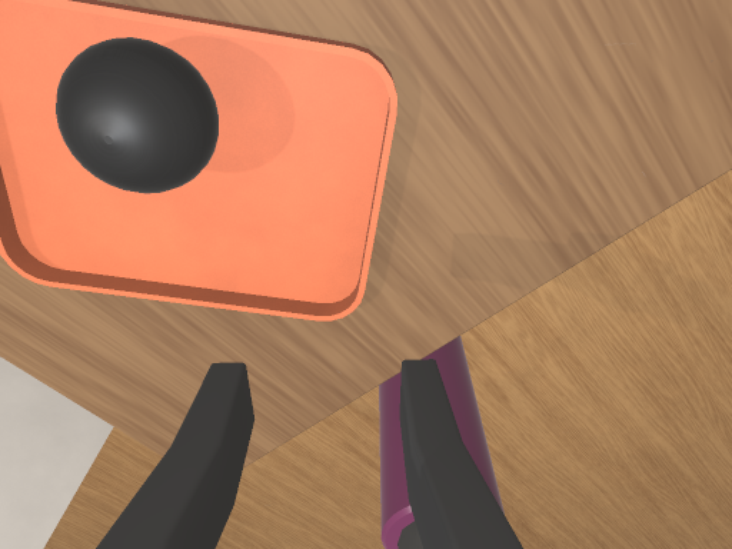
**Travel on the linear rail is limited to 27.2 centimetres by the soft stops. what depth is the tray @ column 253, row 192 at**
Approx. 22.4 centimetres.

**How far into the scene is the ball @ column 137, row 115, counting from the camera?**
Approx. 15.5 centimetres.

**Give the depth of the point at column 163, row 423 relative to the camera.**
Approx. 31.1 centimetres.

